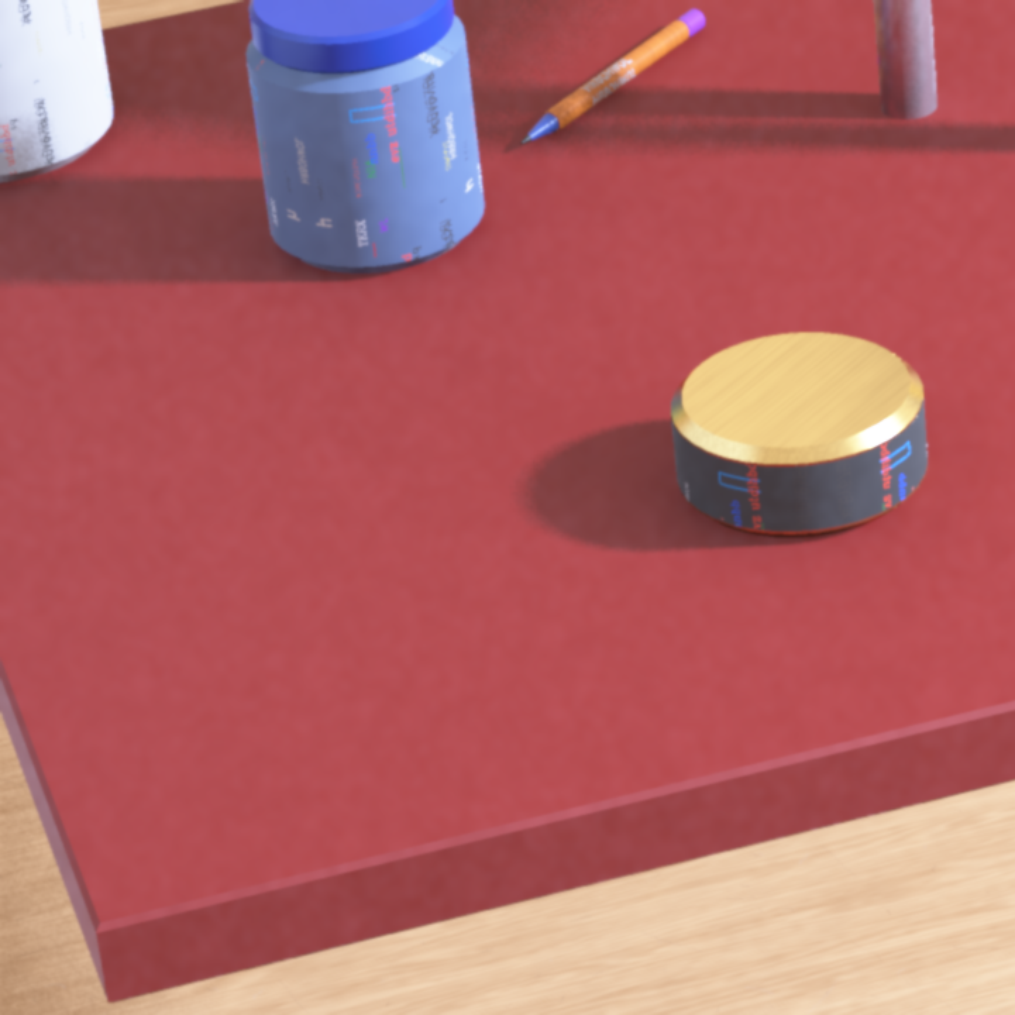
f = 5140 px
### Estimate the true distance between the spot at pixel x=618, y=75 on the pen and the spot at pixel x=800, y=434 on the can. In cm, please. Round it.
34

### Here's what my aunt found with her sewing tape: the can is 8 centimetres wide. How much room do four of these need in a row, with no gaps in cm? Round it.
32

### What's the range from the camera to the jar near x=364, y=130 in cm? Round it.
178

